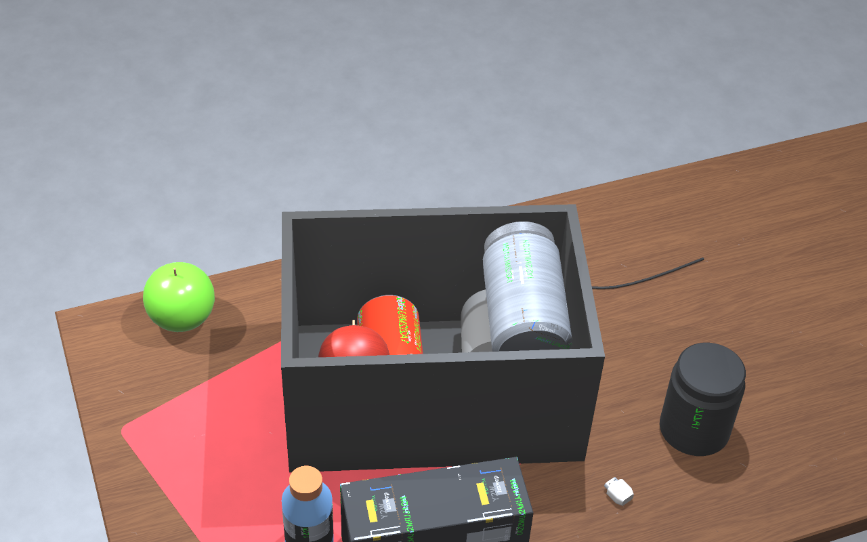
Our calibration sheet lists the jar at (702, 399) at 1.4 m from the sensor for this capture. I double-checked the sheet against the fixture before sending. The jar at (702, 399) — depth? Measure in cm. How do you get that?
Distance: about 140.0 cm (from the question)
No estimate is needed, so the answer is 140.0 cm.
